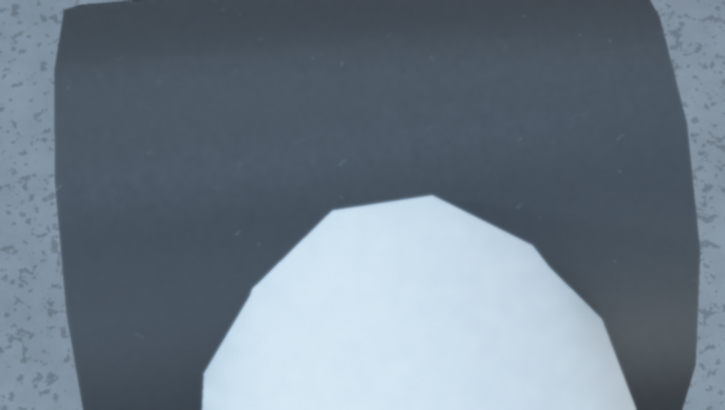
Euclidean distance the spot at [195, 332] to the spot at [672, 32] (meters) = 0.674
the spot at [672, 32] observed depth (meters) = 0.871
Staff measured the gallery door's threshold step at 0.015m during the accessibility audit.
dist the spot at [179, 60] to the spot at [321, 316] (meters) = 0.06
